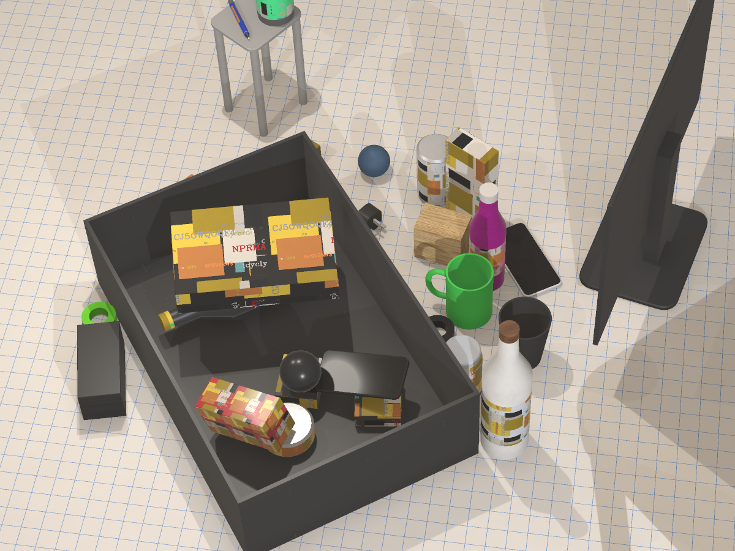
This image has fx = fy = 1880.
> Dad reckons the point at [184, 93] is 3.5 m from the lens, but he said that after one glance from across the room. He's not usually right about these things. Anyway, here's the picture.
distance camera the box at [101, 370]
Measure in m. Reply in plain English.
I'd estimate 3 m.
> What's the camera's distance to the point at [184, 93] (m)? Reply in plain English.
The depth is 3.4 m.
